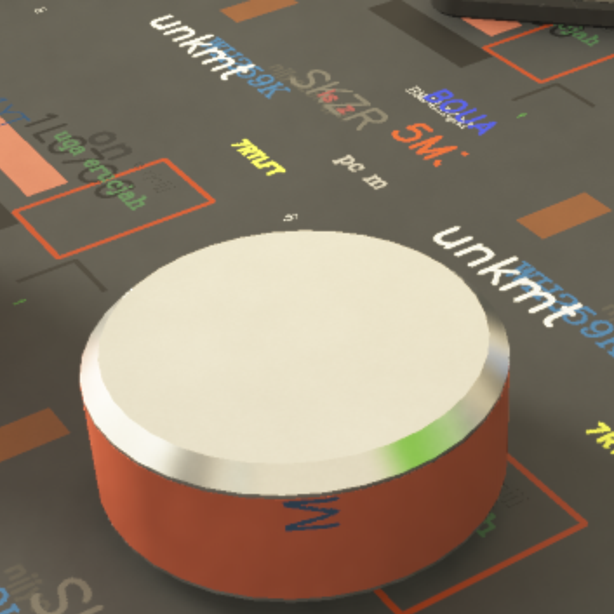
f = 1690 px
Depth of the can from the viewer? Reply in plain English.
The depth is 0.314 m.
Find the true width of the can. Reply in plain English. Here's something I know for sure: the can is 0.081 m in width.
0.081 m
